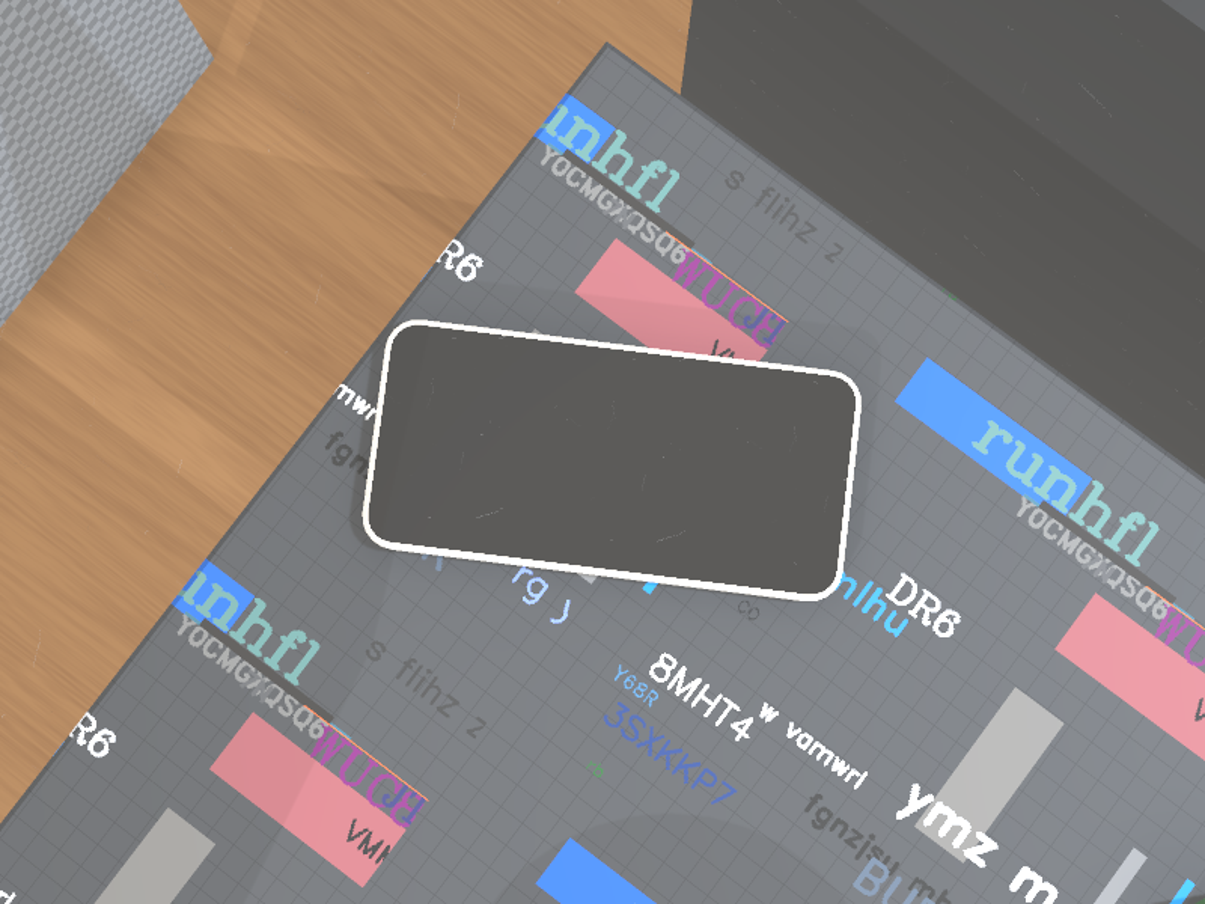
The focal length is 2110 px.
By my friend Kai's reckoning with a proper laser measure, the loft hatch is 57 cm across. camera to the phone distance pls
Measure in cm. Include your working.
True span ≈ 7.6 cm
Opposite edges: (598, 574), (627, 345)
Span in pixels = √((627 - 598)² + (574 - 345)²) = 231 px
Distance = focal length · true span / span in pixels = 2110 · 7.6 / 231 = 69.4 cm
